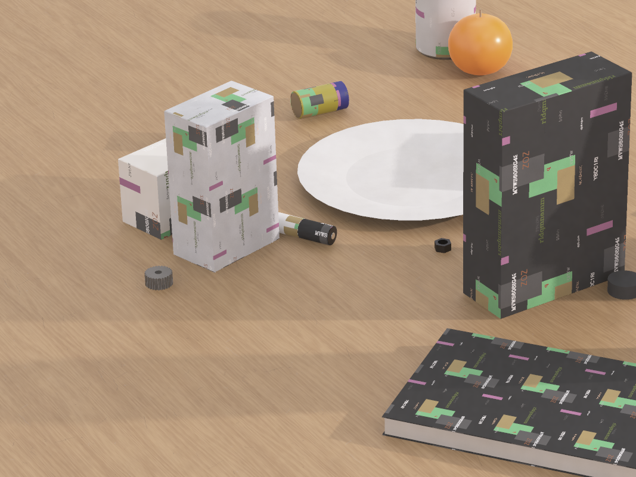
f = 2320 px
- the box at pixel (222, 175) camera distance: 2.35 m
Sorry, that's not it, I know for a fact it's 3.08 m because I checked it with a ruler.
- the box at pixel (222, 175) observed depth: 3.08 m
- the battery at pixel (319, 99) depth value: 3.54 m
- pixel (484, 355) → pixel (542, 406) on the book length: 0.14 m
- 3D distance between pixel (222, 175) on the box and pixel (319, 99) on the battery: 0.49 m
